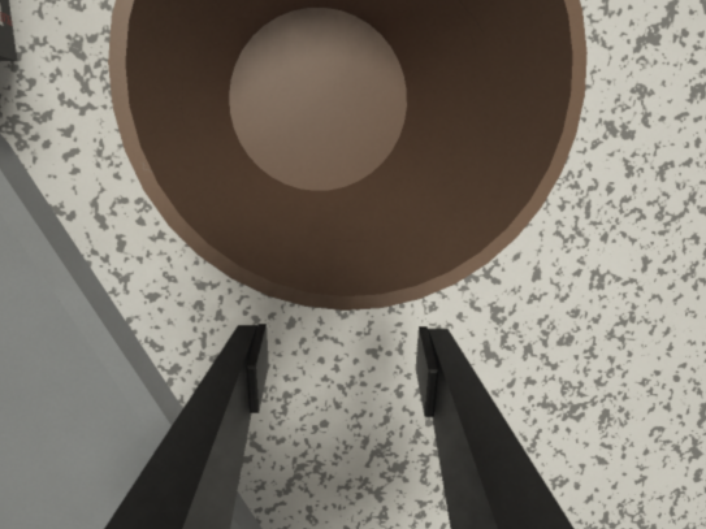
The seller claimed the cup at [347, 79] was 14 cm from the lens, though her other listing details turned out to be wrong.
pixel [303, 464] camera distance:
20.8 cm.
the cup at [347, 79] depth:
17.2 cm.
